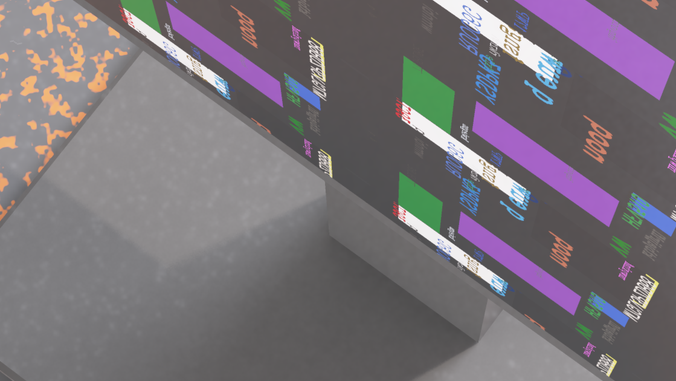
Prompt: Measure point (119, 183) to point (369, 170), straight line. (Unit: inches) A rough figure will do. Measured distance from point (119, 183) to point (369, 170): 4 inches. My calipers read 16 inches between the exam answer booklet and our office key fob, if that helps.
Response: 4 inches

